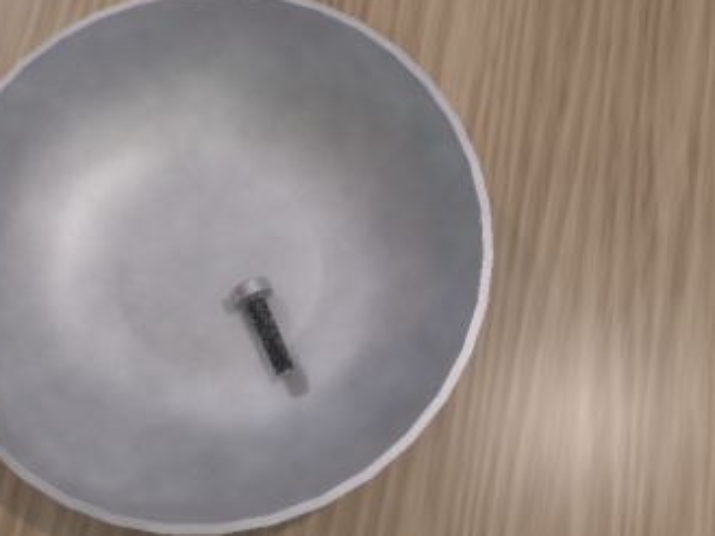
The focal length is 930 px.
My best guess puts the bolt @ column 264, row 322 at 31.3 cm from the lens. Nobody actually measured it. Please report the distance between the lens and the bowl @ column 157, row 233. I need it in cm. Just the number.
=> 34.8
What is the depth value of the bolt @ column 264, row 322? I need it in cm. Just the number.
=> 32.7
